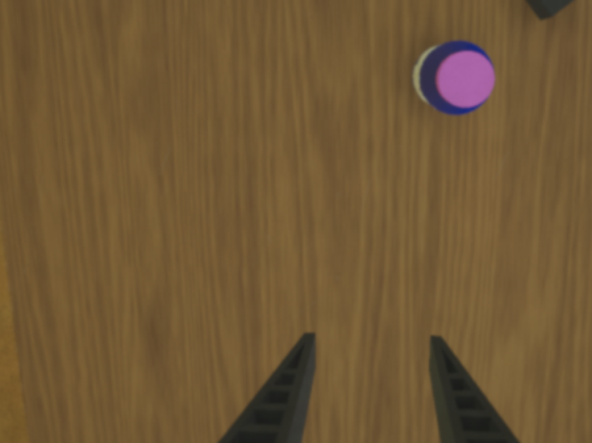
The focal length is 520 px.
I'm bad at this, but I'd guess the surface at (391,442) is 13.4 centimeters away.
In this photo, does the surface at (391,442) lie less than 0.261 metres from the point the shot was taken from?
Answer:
no
